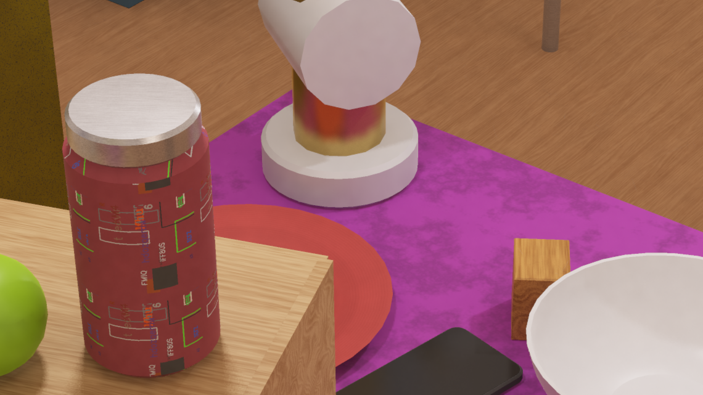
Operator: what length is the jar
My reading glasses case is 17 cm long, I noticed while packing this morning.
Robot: My estimate is 14.2 cm.
